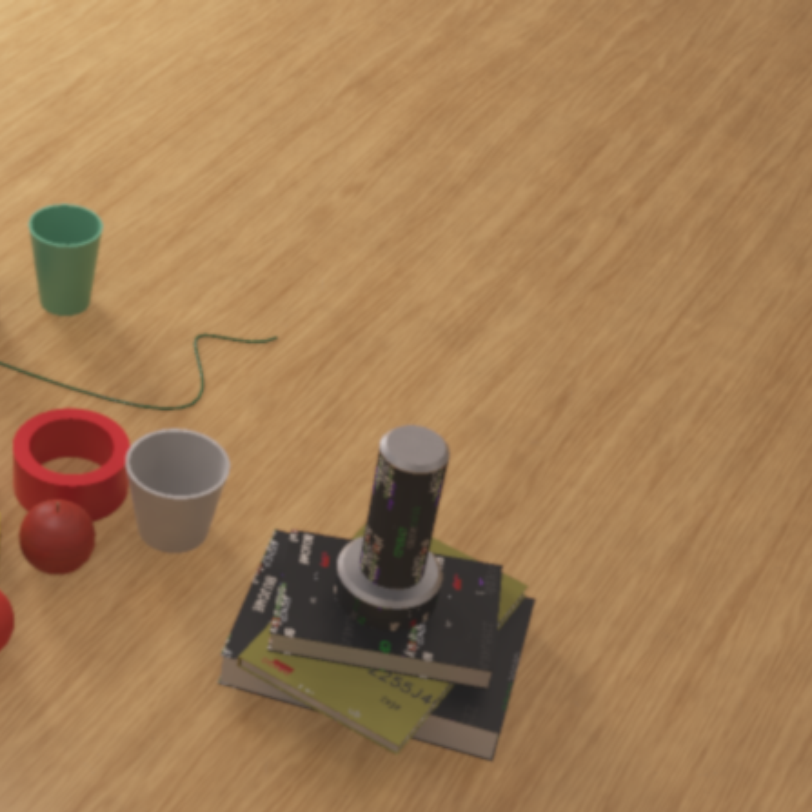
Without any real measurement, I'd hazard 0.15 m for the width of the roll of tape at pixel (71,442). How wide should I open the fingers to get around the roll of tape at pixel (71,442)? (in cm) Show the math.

Distance from the camera ≈ 156.2 cm
Edge pixels: (14, 462), (126, 467)
Apparent size = √((126 - 14)² + (467 - 462)²) = 112 px
Focal length ≈ 1770 px
Actual size = distance from the camera × apparent size / focal length = 156.2 × 112 / 1770 = 9.9 cm
